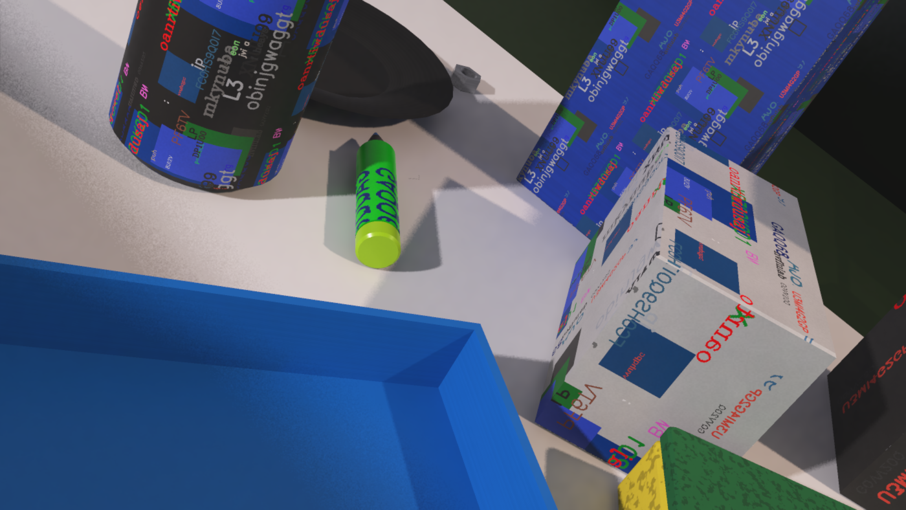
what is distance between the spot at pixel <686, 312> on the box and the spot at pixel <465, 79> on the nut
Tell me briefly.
roughly 264mm
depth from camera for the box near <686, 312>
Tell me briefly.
Maybe 261mm.
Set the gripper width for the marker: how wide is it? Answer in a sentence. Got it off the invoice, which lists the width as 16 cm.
That 16 cm doesn't fit this picture. I'd estimate 16mm.
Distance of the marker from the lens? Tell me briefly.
Looks like 328mm.
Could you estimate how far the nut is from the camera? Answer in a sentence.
It's roughly 489mm from the lens.
